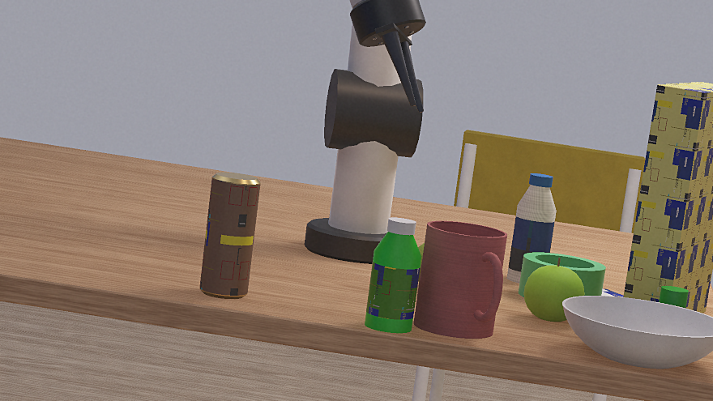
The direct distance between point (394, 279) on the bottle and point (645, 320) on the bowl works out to 31 cm.
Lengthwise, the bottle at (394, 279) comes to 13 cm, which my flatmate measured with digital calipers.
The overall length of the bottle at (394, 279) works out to 13 cm.
